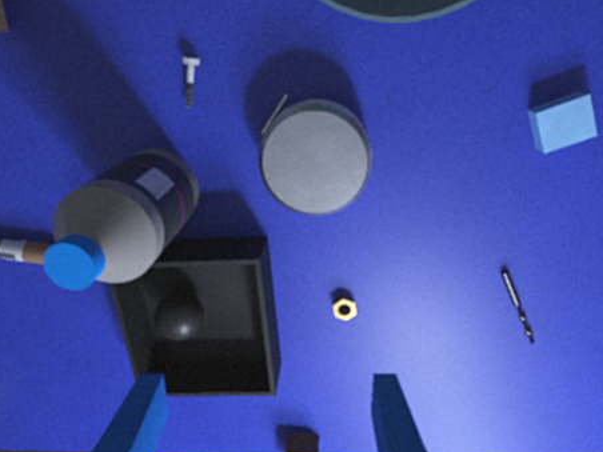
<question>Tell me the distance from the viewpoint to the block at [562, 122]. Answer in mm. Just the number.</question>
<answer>344</answer>
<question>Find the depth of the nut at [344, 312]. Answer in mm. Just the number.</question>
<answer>435</answer>
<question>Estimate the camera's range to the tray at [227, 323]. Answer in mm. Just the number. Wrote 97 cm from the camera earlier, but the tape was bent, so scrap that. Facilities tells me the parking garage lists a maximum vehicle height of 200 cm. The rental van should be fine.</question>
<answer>451</answer>
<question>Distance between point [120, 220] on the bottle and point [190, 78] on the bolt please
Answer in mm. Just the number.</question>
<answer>129</answer>
